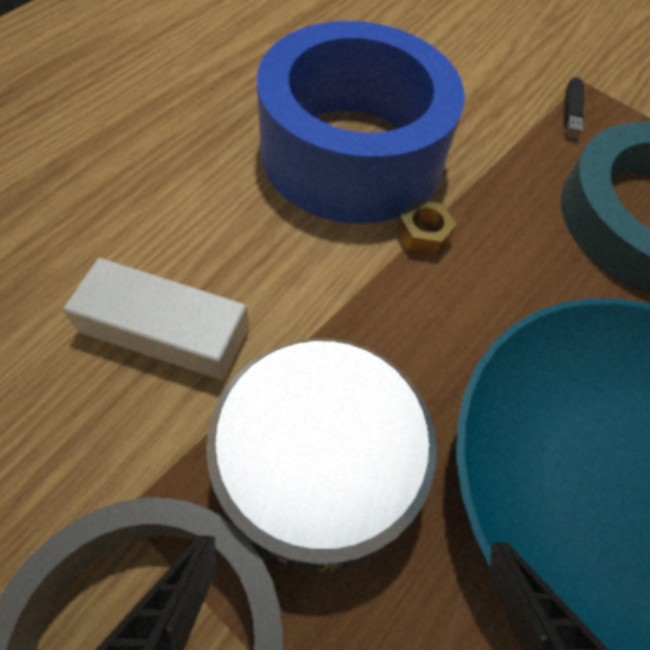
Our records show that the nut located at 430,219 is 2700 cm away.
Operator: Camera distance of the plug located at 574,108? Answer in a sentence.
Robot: That's 33.9 cm.
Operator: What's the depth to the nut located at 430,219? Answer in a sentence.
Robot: Roughly 29.3 cm. The 2700 cm figure must have the wrong number or unit.
